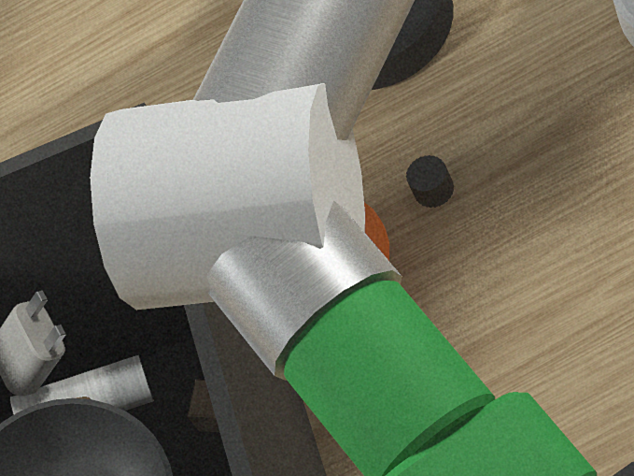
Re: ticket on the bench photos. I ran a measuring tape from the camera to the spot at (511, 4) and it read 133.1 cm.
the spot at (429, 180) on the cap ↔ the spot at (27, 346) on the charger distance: 28.4 cm
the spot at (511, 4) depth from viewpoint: 133.1 cm
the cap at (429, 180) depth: 125.9 cm
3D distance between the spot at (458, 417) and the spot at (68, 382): 41.2 cm
